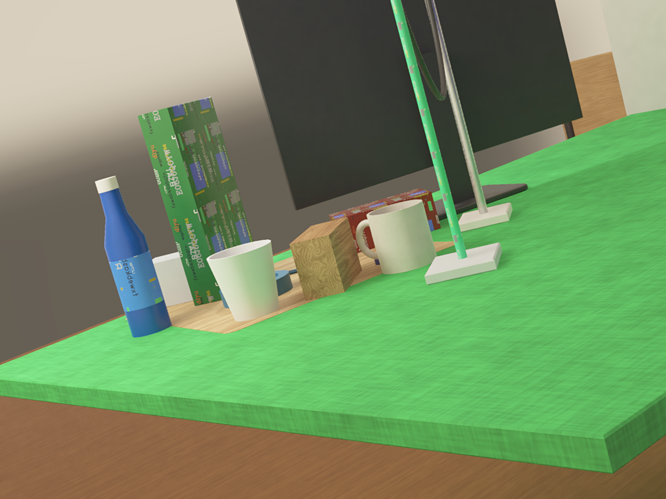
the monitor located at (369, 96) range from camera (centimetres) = 192.8
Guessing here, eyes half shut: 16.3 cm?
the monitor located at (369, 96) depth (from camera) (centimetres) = 192.8
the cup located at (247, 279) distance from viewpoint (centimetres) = 148.2
